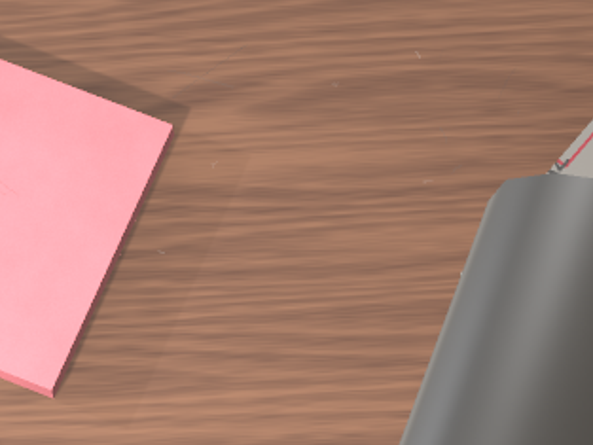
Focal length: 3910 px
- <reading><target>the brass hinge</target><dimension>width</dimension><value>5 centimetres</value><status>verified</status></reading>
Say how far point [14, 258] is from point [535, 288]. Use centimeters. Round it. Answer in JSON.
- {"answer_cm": 72}
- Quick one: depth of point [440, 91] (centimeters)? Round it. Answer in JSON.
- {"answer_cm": 142}
